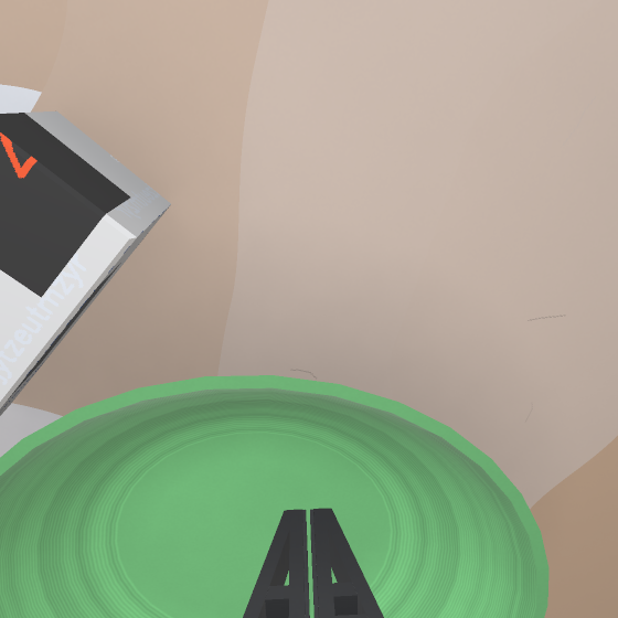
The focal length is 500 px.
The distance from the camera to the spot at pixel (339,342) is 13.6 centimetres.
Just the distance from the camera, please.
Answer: 13.6 centimetres
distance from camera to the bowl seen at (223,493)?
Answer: 14.9 centimetres
